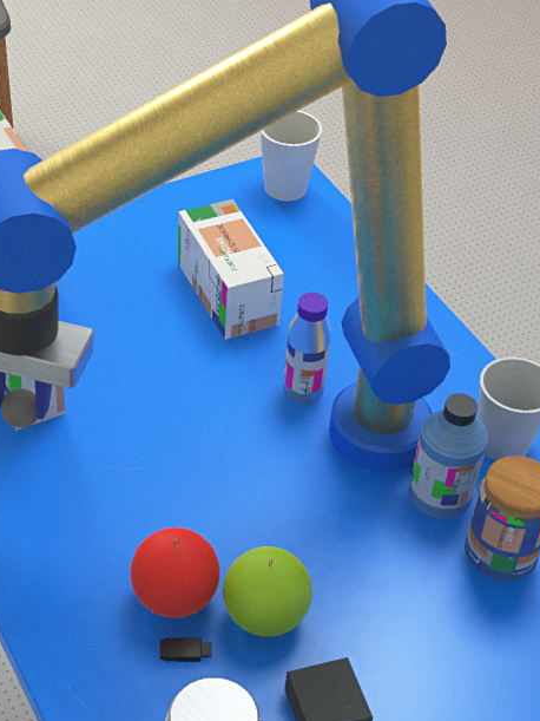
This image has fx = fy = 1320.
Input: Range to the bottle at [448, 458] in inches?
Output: 48.6 in from the camera.
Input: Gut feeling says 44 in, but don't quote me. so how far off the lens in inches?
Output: Somewhere near 48.6 in.
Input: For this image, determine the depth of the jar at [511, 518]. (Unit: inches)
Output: Estimated at 46.5 in.
